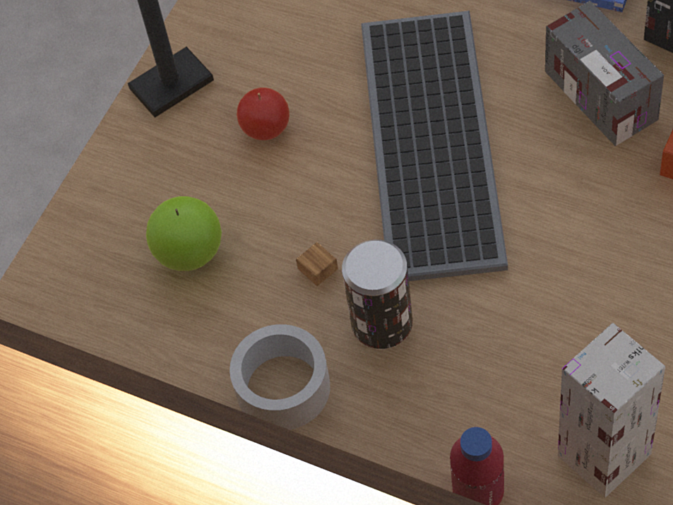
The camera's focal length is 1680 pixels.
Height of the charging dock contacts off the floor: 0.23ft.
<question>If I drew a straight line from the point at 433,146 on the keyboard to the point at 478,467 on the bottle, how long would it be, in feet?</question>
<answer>1.4ft.</answer>
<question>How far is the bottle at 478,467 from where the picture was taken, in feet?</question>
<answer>5.3ft.</answer>
